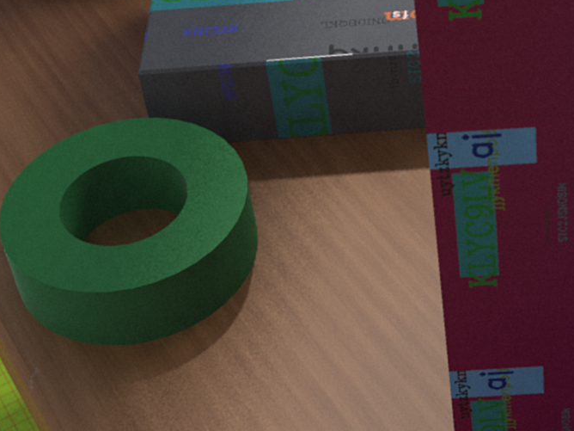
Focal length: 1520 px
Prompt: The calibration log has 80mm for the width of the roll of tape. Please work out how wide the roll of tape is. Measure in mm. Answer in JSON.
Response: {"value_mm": 80}

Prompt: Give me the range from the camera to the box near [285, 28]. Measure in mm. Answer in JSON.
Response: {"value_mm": 554}

